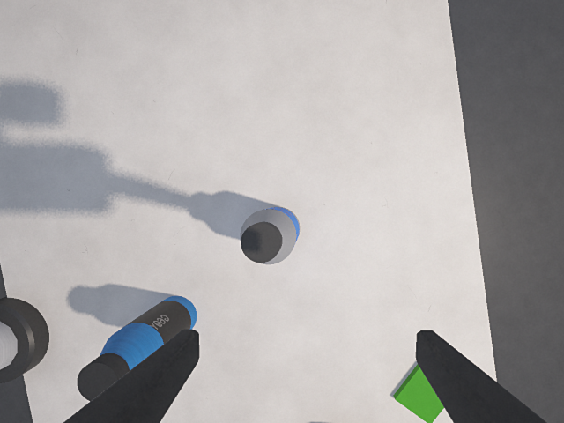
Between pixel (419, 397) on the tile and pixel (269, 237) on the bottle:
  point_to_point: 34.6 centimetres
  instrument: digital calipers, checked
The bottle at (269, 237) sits 27.6 centimetres from the camera.
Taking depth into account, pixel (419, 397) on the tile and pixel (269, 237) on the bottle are 34.6 centimetres apart.
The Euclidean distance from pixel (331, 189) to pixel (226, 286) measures 21.3 centimetres.
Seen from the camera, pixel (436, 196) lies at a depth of 38.4 centimetres.
